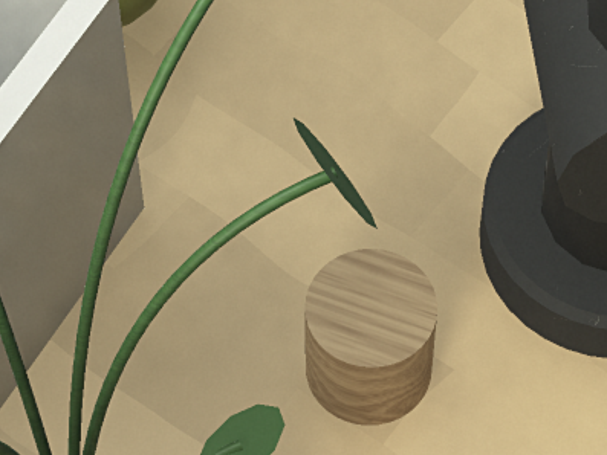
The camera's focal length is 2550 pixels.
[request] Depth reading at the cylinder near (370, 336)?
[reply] 100.5 centimetres.
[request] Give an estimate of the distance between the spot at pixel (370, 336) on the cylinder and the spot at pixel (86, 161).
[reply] 13.2 centimetres.
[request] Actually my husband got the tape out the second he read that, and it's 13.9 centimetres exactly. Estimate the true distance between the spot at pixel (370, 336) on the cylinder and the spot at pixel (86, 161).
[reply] 13.9 centimetres.
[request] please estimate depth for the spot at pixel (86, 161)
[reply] 105.8 centimetres.
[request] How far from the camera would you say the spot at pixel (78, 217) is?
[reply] 108.3 centimetres.
